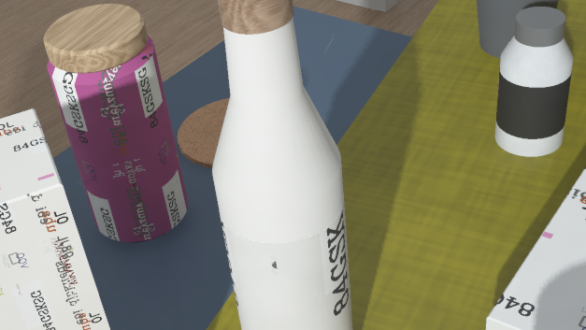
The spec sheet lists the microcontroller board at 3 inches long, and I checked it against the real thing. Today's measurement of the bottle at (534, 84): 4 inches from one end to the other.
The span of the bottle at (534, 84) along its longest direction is 4 inches.
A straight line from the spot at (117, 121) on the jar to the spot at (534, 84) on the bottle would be 11 inches long.
